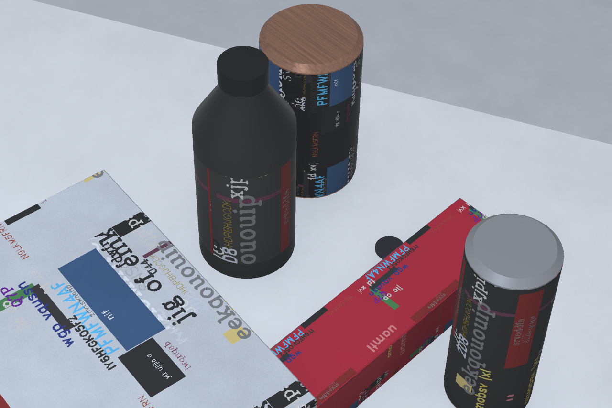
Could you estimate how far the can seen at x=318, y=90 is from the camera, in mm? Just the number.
854
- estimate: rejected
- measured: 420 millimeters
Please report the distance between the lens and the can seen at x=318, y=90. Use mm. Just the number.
420
